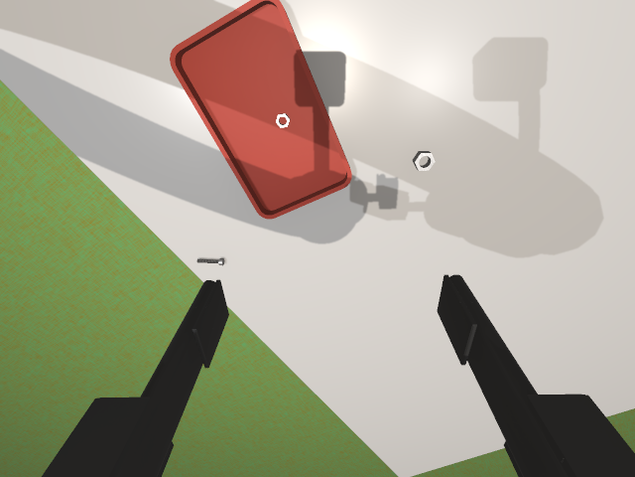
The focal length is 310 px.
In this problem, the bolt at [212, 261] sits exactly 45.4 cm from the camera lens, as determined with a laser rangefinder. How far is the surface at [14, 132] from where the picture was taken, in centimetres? The distance between the lens and the surface at [14, 132] is 115.4 cm.
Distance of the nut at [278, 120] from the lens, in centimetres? The camera is separated from the nut at [278, 120] by 35.8 cm.
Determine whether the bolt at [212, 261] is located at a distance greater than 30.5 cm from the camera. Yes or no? yes
